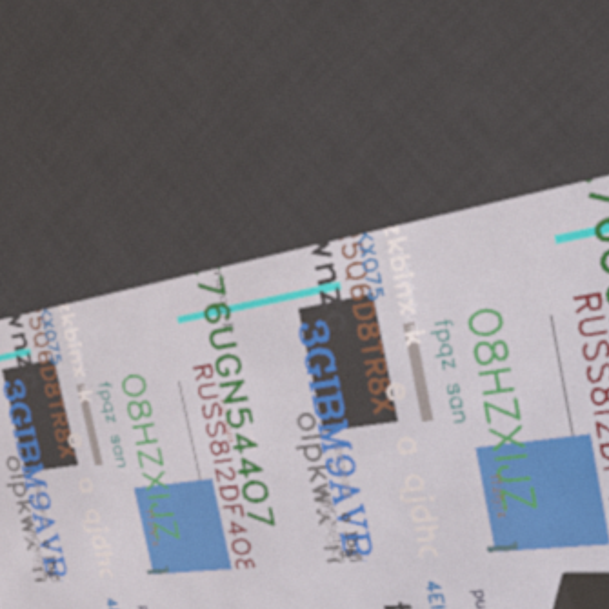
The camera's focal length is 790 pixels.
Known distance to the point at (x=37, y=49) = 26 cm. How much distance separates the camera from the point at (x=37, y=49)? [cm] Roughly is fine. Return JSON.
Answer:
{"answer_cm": 26}
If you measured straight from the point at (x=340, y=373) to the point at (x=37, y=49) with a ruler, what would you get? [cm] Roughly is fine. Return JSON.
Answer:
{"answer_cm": 14}
